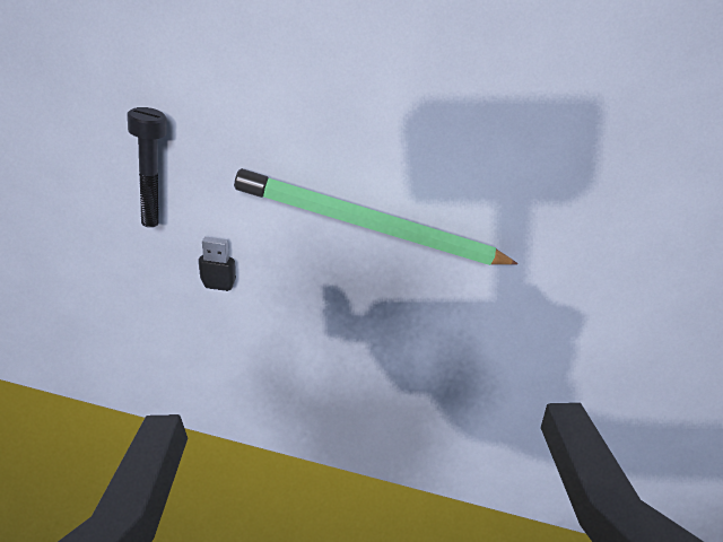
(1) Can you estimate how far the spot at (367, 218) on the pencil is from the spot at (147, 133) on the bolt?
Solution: roughly 9.9 cm
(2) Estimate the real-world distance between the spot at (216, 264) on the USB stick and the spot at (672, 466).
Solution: roughly 33.1 cm
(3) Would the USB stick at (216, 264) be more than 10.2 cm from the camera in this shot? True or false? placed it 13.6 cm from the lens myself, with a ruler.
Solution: true
